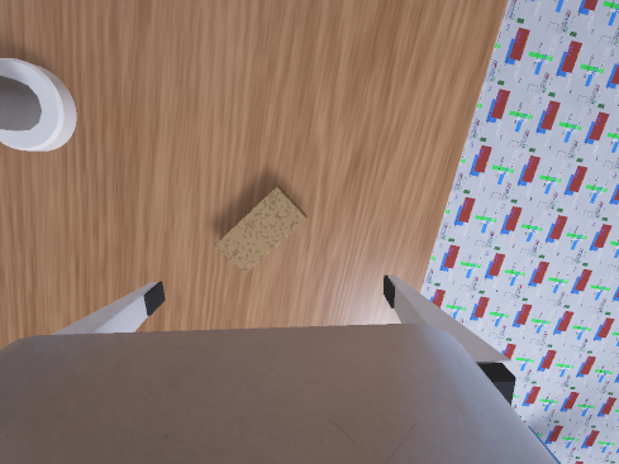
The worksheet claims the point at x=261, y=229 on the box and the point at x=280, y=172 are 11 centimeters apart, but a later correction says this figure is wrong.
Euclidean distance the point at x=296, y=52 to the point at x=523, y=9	98 centimeters
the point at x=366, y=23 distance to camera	30 centimeters
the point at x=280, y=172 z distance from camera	33 centimeters
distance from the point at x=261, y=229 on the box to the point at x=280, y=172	7 centimeters
